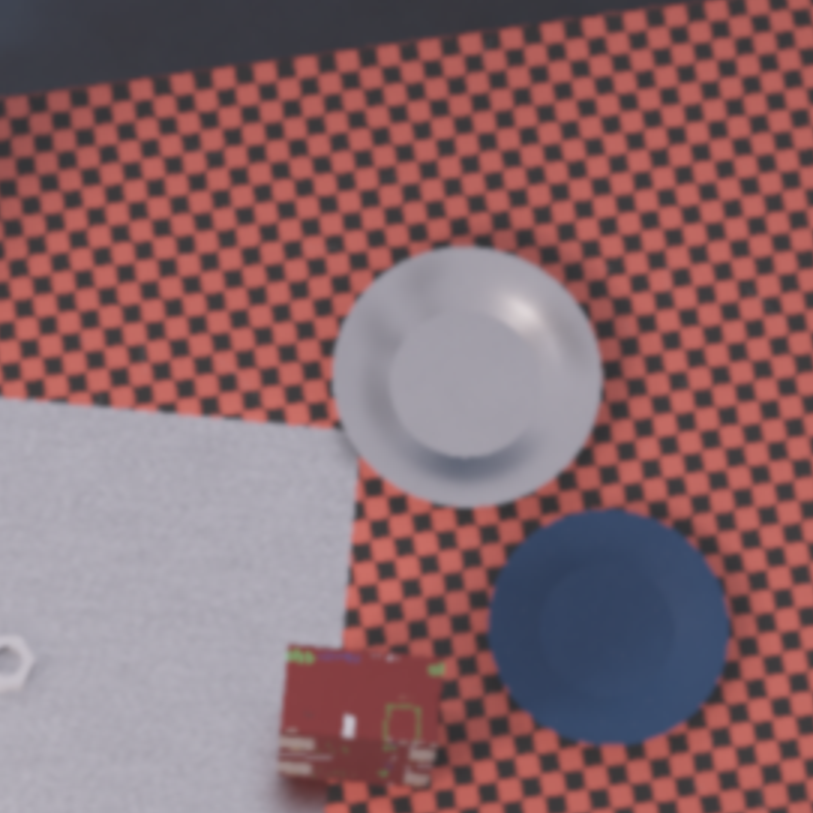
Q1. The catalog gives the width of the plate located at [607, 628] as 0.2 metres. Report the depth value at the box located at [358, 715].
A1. 3.34 metres

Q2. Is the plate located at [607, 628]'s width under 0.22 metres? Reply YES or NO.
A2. YES

